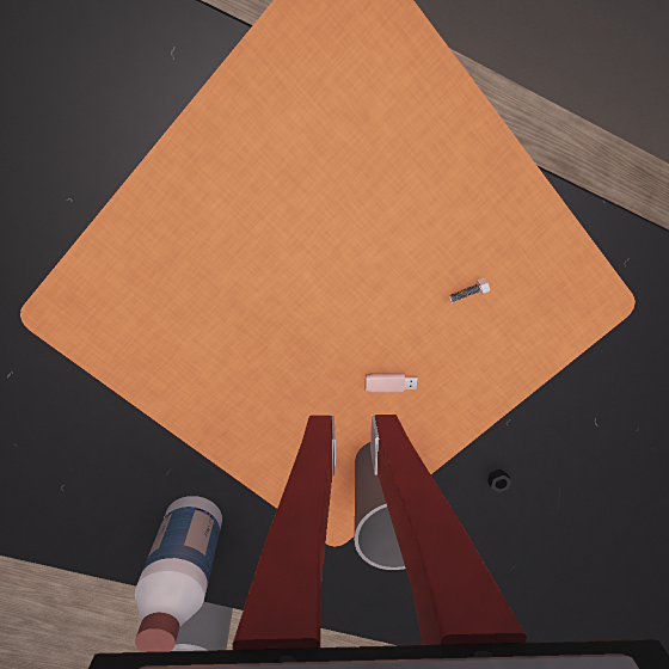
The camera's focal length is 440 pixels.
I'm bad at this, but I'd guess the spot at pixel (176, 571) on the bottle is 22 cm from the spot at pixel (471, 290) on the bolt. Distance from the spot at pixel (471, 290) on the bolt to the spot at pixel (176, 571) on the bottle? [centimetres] about 34 cm
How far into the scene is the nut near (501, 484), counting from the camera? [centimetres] about 46.1 cm
